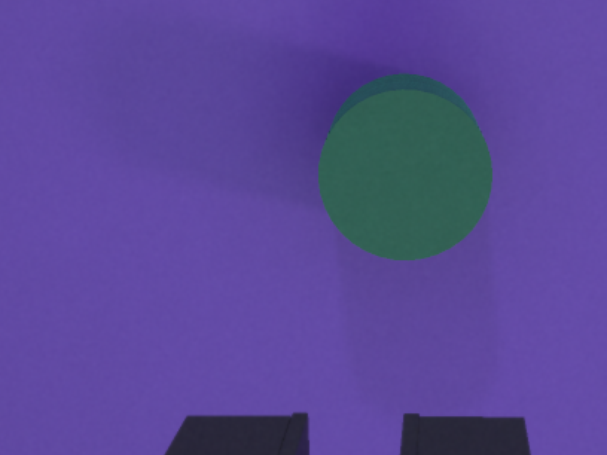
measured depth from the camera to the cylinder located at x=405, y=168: 20 centimetres
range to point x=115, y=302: 24 centimetres
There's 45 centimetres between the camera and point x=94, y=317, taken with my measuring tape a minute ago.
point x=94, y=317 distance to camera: 45 centimetres
